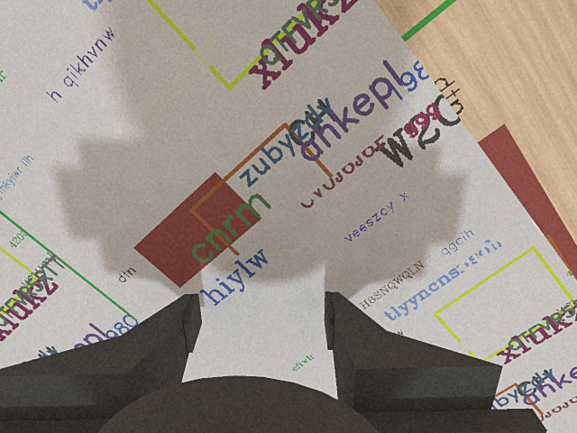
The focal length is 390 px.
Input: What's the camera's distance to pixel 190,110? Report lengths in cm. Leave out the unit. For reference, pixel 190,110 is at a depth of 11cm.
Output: 11
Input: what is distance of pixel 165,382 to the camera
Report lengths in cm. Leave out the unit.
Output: 9.8
